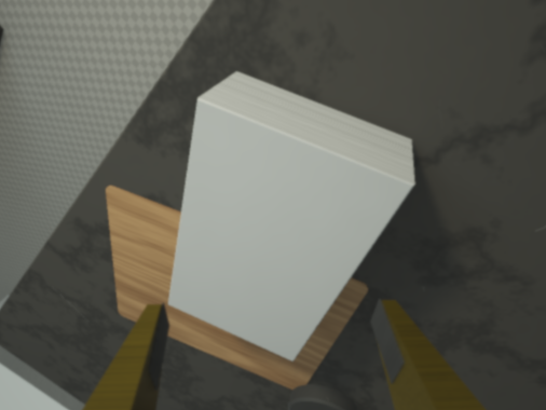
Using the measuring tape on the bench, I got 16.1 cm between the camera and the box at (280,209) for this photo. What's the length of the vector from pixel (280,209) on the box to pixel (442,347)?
It comes to 17.6 cm.
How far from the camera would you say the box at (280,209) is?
Depth: 16.1 cm.
